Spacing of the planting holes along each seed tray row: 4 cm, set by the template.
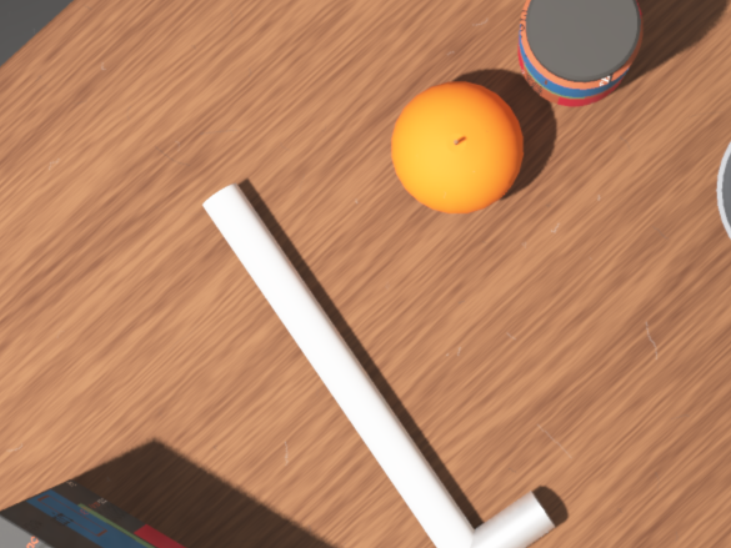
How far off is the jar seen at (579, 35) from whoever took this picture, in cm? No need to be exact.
100 cm
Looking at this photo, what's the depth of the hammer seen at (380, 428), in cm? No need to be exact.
111 cm
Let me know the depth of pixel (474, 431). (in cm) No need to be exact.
113 cm
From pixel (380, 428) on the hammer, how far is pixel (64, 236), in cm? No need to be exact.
23 cm
